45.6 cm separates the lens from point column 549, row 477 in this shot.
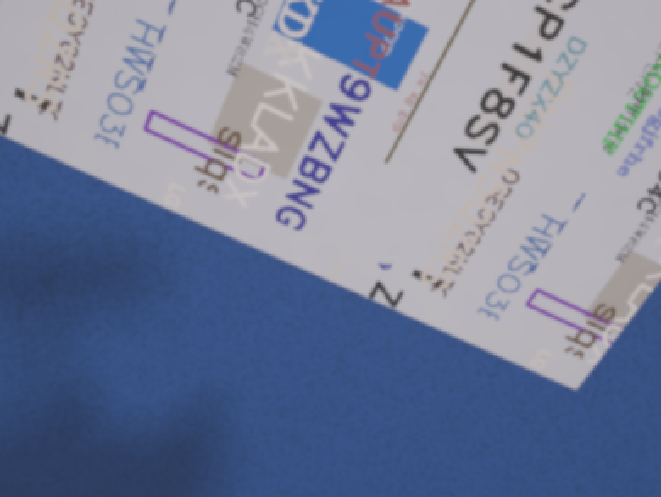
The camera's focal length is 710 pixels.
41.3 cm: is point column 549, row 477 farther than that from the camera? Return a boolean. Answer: True
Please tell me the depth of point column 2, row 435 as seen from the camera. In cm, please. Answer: About 43.4 cm.
